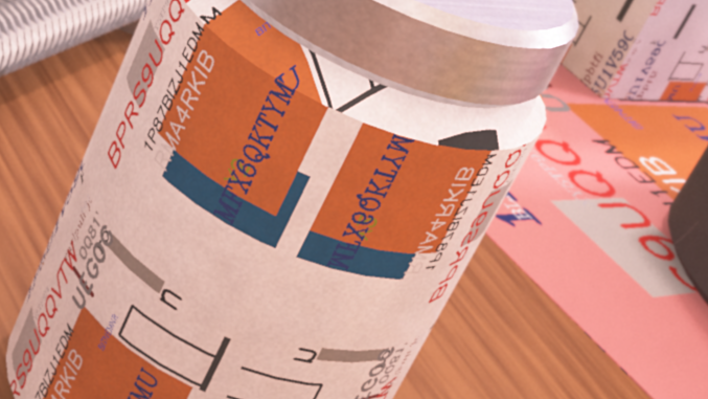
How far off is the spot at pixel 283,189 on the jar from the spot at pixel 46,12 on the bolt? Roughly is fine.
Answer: ~16 centimetres.
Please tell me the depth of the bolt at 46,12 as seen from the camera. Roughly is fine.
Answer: ~40 centimetres.
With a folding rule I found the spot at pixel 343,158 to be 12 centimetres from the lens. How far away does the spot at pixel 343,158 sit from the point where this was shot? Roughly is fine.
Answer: 12 centimetres.
